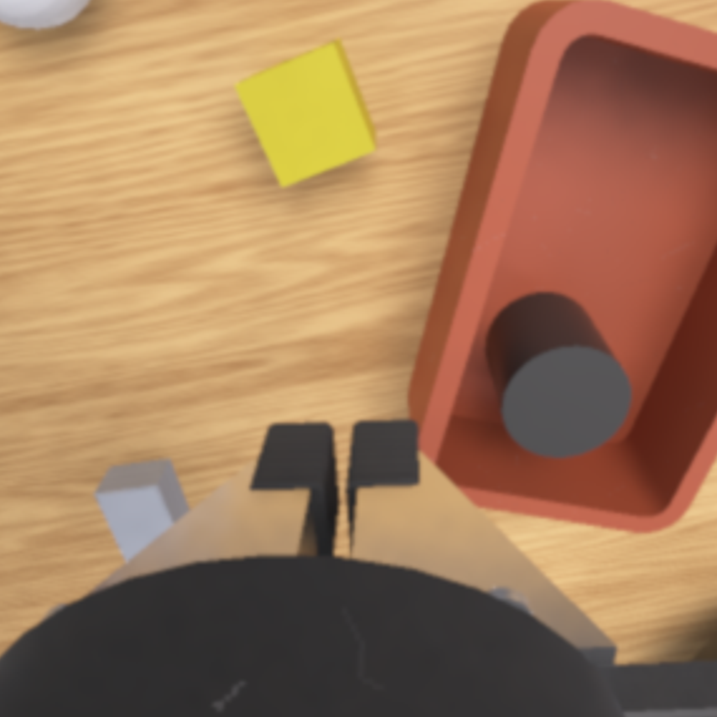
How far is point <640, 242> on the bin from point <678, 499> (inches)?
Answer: 3.7 inches
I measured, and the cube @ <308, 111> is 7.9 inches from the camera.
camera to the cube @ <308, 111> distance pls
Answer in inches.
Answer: 7.9 inches
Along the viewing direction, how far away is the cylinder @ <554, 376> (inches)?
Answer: 8.5 inches
